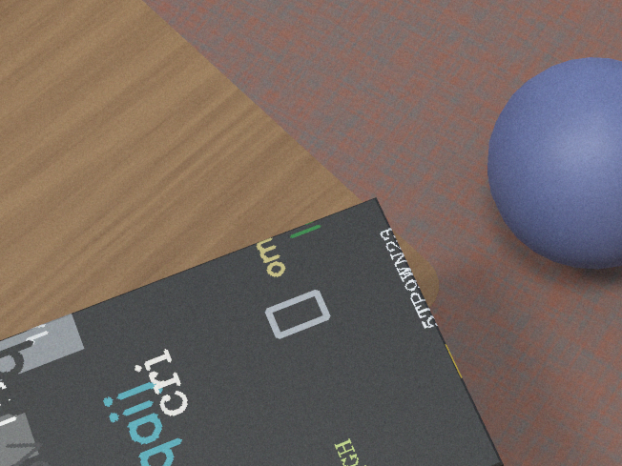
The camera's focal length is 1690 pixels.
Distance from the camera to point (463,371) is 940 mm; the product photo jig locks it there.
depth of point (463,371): 940 mm.
